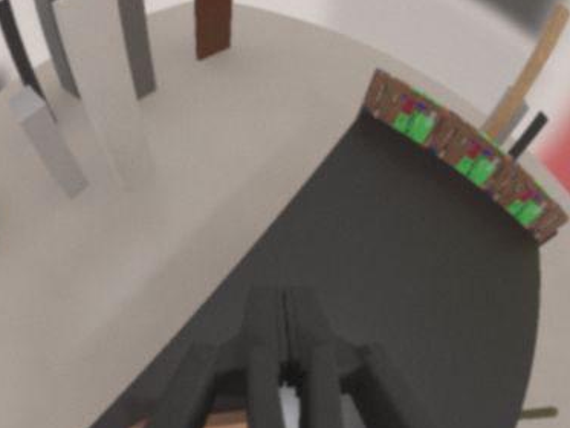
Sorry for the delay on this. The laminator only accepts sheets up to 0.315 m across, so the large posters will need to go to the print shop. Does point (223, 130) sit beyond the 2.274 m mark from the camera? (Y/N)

N

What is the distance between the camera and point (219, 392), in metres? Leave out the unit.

0.062

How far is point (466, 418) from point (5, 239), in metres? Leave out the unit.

2.343

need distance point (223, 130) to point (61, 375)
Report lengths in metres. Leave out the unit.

1.897

